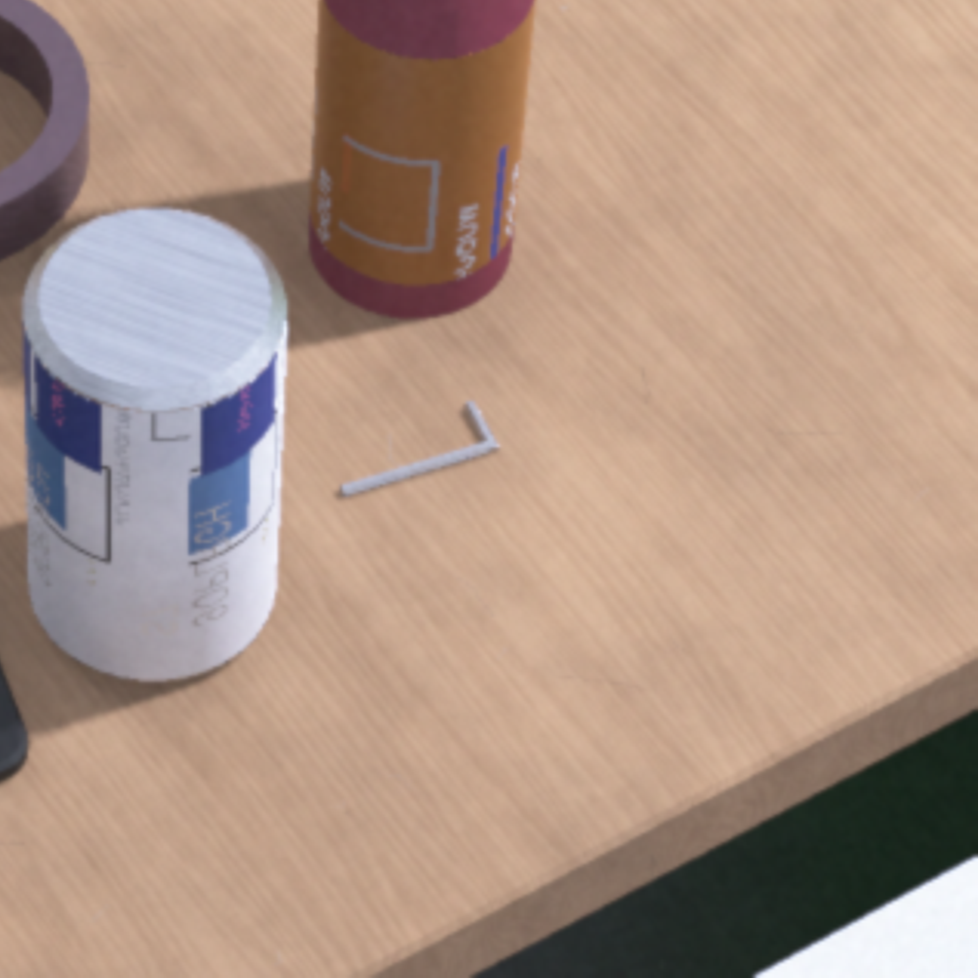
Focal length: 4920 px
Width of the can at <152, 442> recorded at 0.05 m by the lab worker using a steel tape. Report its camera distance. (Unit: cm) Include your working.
True size: about 5.0 cm (from the question)
Opposite edges: (26, 445), (279, 445)
Apparent size = 279 - 26 = 253 px
Distance from the camera = focal length * true size / apparent size = 4920 * 5.0 / 253 = 97.2 cm
